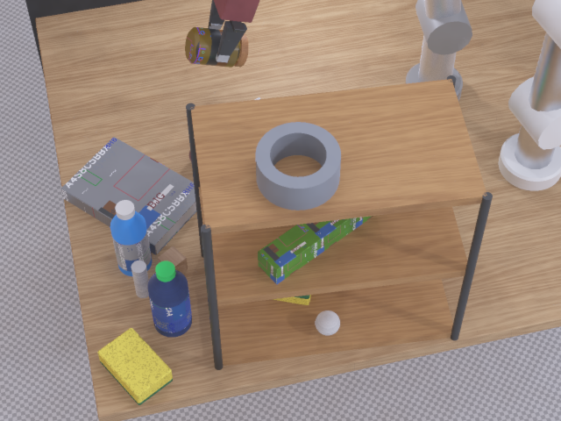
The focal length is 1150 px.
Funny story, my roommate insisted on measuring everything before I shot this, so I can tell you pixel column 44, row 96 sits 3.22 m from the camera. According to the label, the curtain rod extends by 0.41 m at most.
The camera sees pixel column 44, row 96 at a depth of 3.22 m.
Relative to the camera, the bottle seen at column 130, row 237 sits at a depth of 1.88 m.
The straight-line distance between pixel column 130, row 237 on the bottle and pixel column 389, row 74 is 0.66 m.
